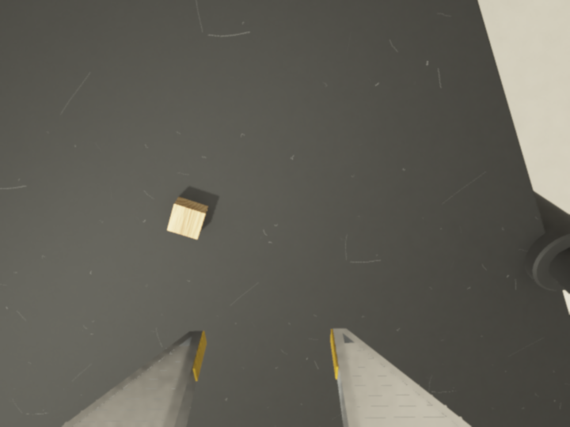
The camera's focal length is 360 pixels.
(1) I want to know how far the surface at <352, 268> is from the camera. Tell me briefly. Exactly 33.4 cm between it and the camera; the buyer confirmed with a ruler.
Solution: That's 33.4 cm.
